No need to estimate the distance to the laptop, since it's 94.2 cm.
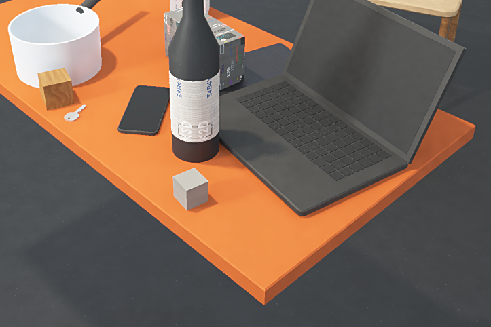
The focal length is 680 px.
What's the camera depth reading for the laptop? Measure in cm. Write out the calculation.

Distance = 94.2 cm (from the question)
There's nothing to calculate: the depth is 94.2 cm.
